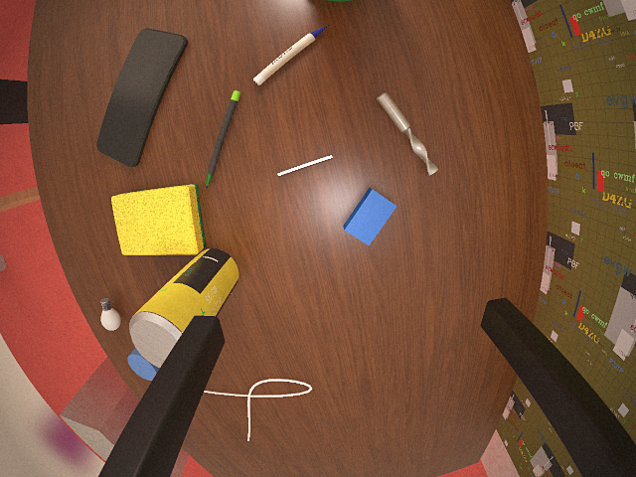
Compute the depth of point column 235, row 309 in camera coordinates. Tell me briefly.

It's about 0.294 m away.

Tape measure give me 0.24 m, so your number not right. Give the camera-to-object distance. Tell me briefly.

It's 0.24 m away.

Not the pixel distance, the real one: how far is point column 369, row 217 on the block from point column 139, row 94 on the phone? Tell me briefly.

Straight line: 0.223 m.

